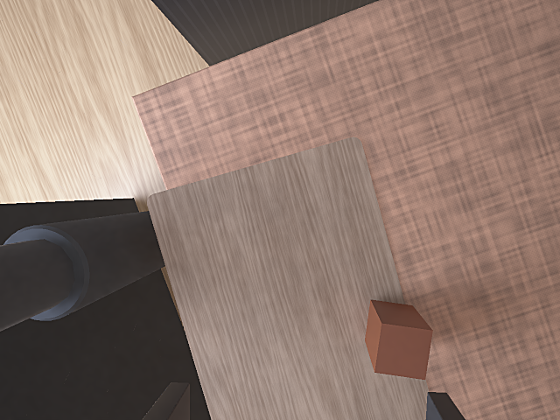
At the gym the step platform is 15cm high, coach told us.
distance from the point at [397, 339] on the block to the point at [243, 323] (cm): 15
